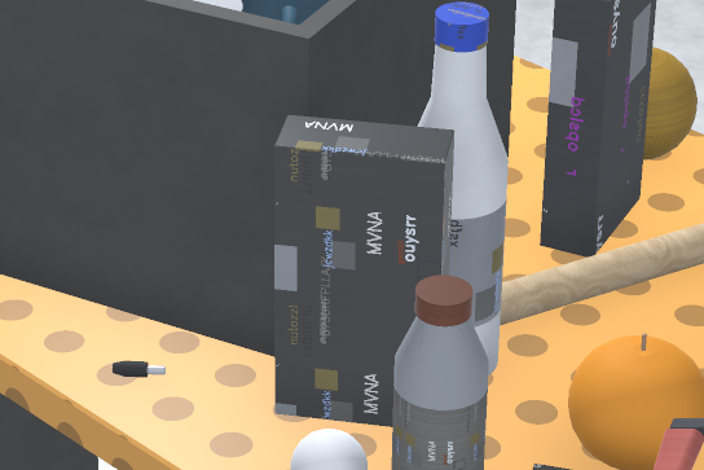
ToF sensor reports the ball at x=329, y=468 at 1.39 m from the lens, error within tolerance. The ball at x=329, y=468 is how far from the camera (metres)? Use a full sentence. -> The range from the camera to the ball at x=329, y=468 is 1.39 m.
